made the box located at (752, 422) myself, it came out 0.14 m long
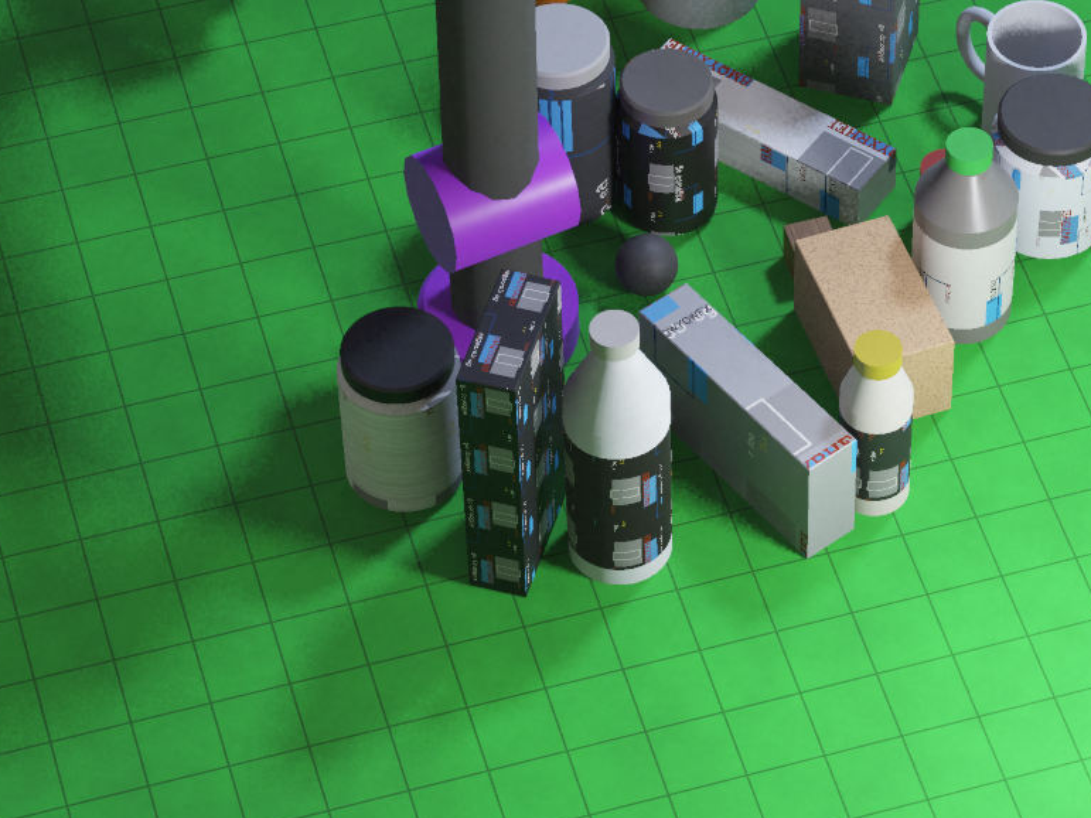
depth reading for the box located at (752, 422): 2.17 m
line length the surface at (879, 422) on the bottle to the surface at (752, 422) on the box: 0.06 m
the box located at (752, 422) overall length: 0.14 m
